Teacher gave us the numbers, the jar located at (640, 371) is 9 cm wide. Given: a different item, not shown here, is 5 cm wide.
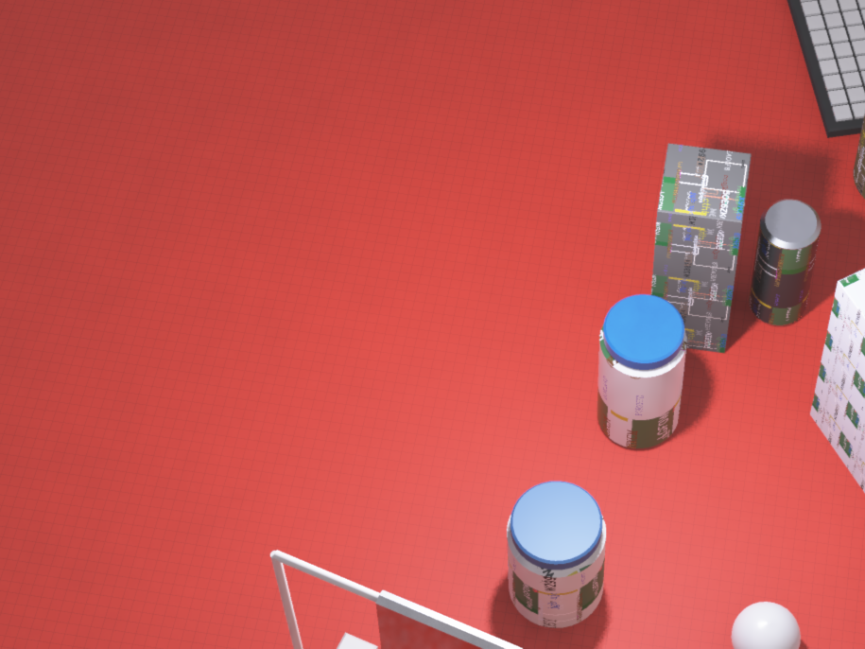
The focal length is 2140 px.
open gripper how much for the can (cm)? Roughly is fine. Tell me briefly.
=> 7 cm
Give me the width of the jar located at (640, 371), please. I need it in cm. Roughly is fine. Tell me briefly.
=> Based on your figure, 9 cm.
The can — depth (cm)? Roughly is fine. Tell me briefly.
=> It's 238 cm away.
